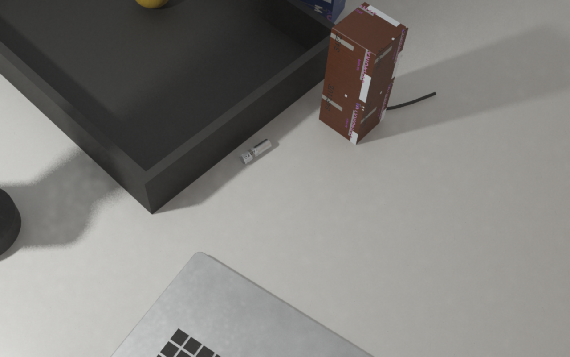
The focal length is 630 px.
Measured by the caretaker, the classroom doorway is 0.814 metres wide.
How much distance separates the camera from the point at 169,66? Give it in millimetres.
1017mm
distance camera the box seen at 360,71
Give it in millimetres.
834mm
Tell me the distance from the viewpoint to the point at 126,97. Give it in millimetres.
976mm
